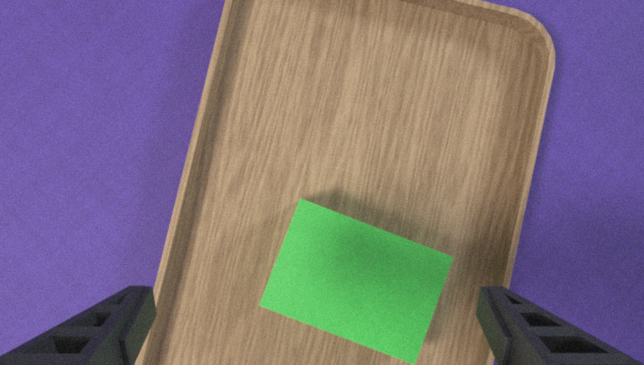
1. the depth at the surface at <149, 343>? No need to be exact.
24 cm
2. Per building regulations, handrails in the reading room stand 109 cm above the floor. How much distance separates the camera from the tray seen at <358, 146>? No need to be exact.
26 cm
